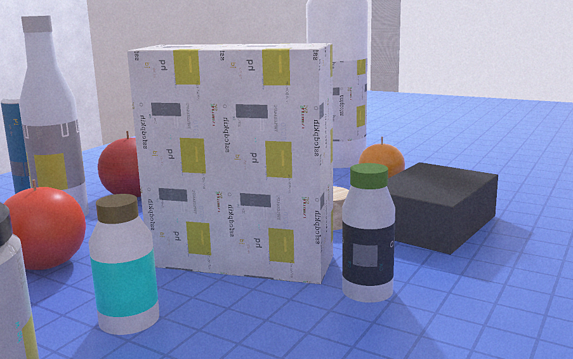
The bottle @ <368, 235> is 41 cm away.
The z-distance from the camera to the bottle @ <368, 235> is 41 cm.
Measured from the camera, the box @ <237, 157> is 44 cm away.
